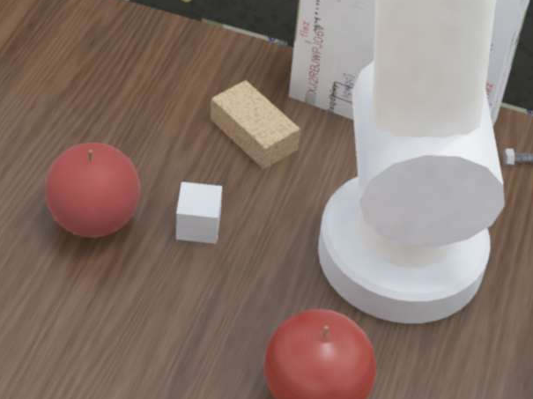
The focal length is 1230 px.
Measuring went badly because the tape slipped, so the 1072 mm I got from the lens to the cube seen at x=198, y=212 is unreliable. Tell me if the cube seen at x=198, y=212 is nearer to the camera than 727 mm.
No.

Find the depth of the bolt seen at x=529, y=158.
1006 mm.

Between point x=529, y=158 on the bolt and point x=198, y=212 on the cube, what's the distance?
283 mm.

